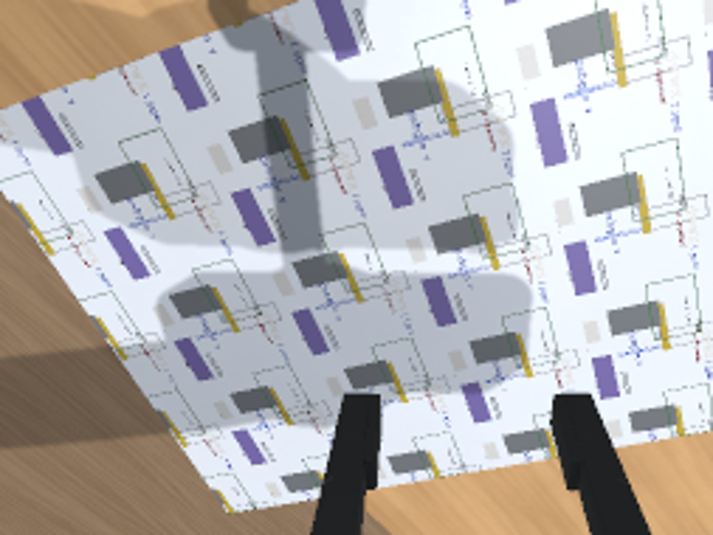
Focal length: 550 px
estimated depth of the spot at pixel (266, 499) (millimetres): 286
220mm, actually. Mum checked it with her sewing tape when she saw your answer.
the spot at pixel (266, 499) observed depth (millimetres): 220
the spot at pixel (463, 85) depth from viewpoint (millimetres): 126
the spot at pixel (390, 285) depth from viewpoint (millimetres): 160
